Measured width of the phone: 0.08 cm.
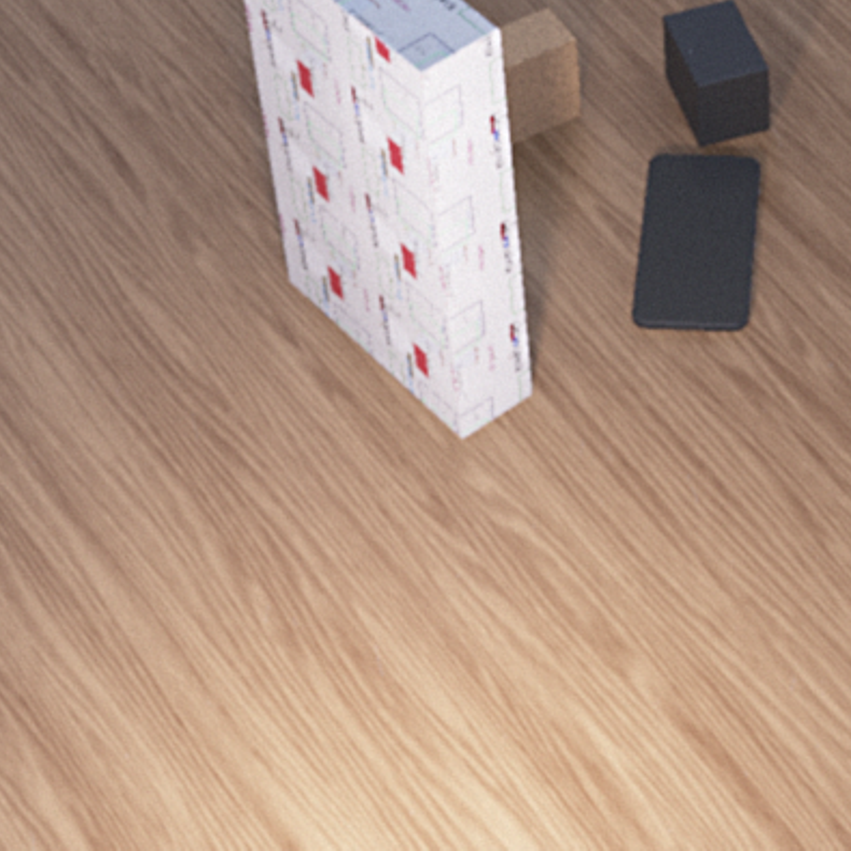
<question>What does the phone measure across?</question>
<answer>Roughly 0.08 m. The 0.08 cm figure must have the wrong number or unit.</answer>
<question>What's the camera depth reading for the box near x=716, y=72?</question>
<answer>I'd estimate 2.27 m.</answer>
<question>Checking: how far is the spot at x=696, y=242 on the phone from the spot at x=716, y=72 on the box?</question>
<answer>They're about 0.12 m apart.</answer>
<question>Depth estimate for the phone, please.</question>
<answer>Estimated at 2.23 m.</answer>
